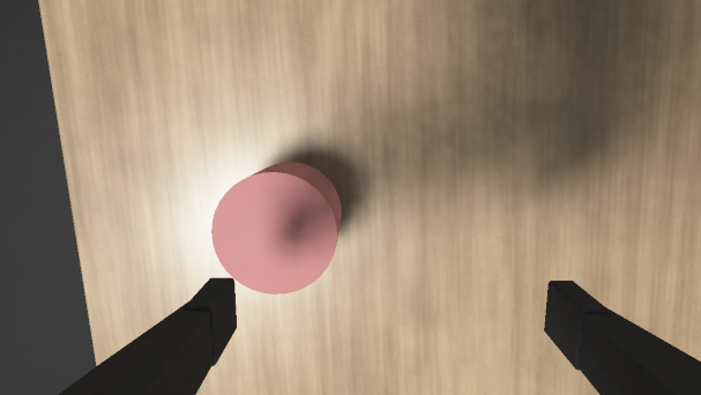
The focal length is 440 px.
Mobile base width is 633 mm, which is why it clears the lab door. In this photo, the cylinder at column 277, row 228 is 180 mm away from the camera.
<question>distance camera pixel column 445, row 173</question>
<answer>221 mm</answer>
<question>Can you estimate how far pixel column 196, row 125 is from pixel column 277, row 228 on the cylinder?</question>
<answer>78 mm</answer>
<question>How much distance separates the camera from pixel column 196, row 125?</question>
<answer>219 mm</answer>
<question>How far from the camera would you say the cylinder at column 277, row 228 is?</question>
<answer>180 mm</answer>
